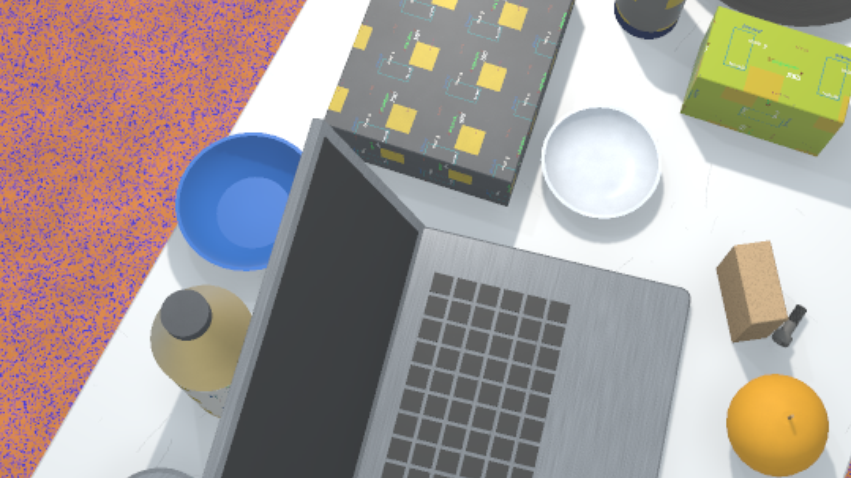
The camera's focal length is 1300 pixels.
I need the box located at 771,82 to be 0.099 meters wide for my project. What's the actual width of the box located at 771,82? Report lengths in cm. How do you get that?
Distance from the camera: about 103.2 cm
Edge pixels: (697, 59), (846, 106)
Size in the image = sqrt((846 - 697)^2 + (106 - 59)^2) = 156 px
Physical size = distance from the camera * size in the image / focal length = 103.2 * 156 / 1300 = 12.4 cm
